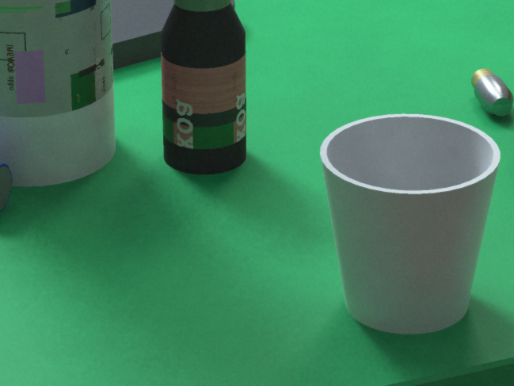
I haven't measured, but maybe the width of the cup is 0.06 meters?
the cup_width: 0.07 meters.
